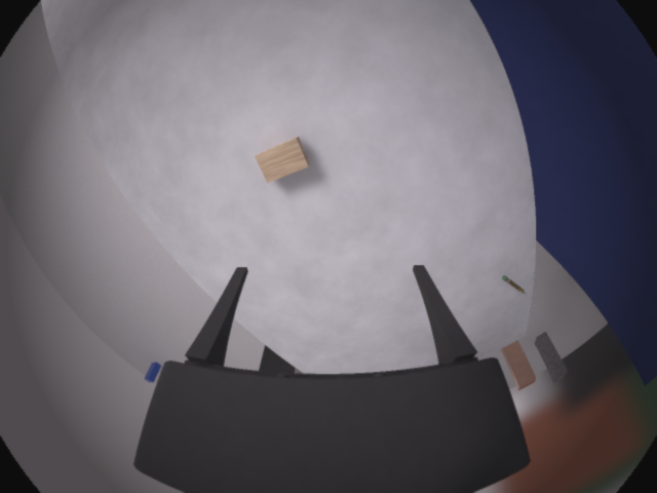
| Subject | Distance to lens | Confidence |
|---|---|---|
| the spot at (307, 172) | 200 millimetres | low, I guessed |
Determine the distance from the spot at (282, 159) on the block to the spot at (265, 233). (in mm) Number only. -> 101
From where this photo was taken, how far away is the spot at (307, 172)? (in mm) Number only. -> 241
